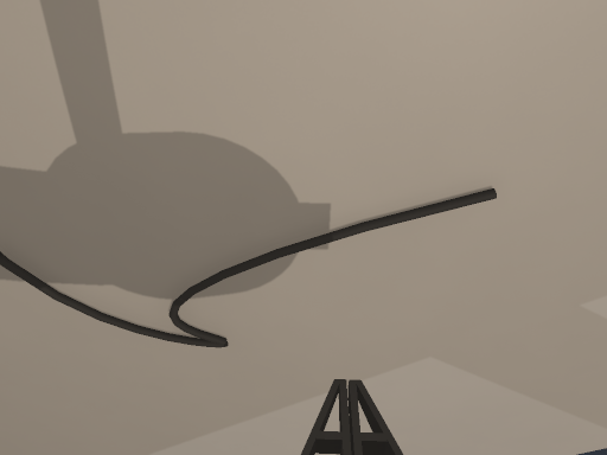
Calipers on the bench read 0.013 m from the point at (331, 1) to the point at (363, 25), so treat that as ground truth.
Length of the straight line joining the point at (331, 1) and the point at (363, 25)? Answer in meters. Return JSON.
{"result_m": 0.013}

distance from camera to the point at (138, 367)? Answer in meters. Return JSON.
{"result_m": 0.271}

